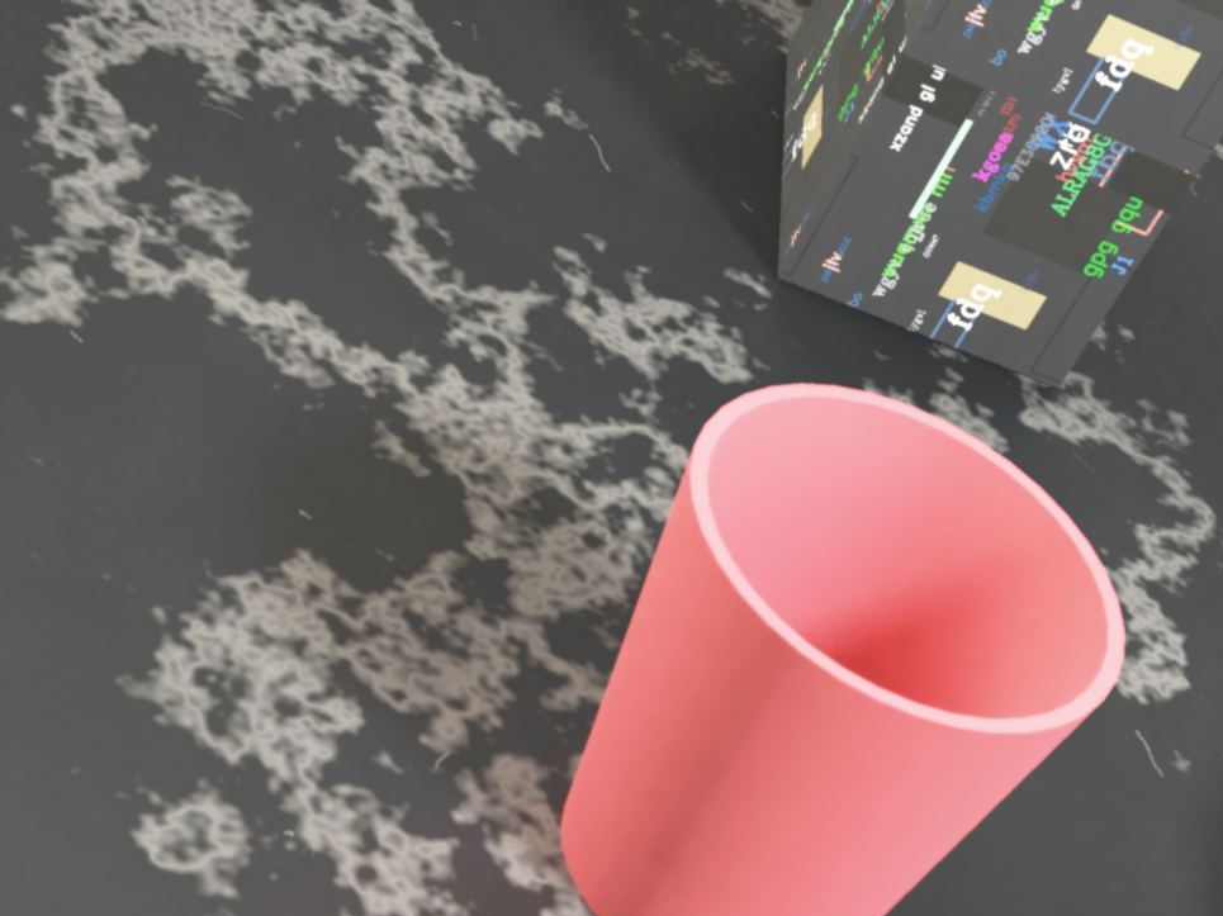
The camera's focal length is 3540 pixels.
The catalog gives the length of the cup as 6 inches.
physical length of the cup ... 6 inches
